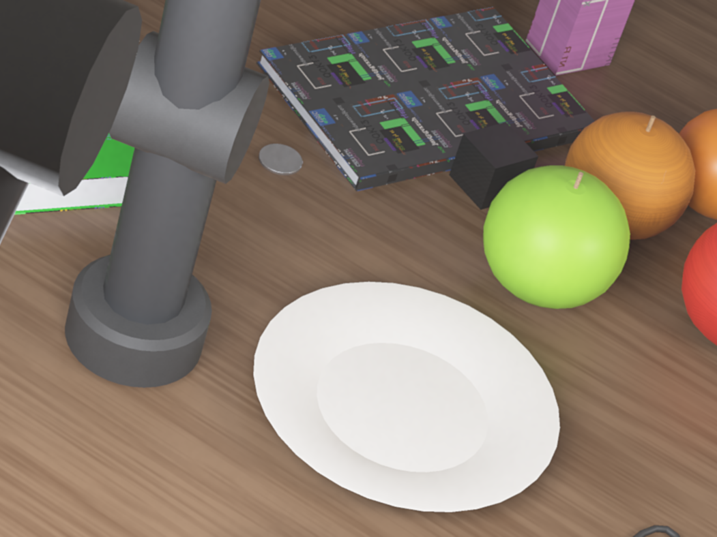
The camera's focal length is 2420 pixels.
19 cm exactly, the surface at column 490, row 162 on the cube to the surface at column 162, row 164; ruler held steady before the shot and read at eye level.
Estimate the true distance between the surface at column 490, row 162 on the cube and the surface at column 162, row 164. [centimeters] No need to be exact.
19 cm
